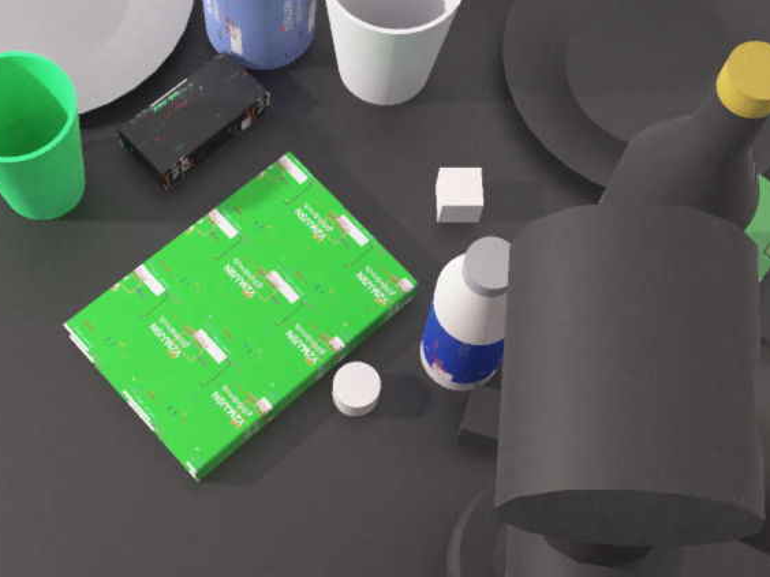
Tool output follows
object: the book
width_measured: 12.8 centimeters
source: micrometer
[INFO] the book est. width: 12.8 centimeters.
